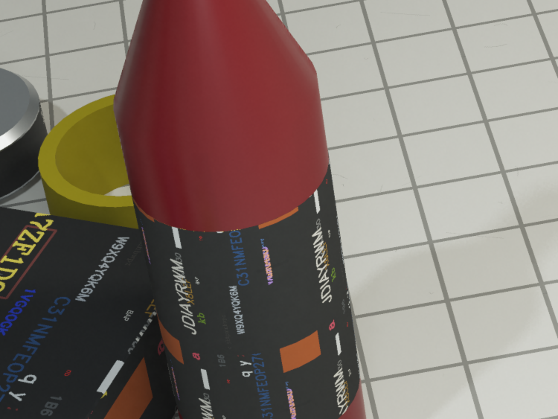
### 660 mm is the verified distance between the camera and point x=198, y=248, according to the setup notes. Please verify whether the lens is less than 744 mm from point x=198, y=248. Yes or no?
yes

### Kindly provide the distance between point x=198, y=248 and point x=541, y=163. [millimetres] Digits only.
238

